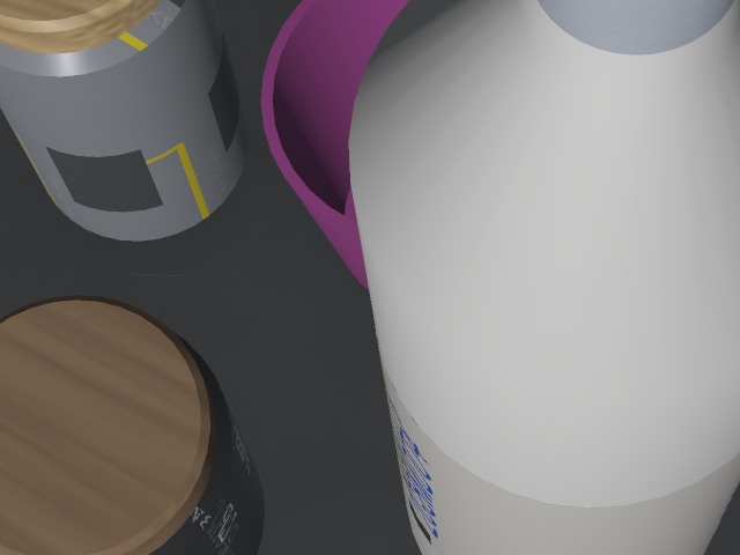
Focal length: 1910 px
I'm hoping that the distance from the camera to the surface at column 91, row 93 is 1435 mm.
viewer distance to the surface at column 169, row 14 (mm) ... 468
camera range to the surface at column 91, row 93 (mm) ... 475
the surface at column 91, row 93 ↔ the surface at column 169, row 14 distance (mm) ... 28
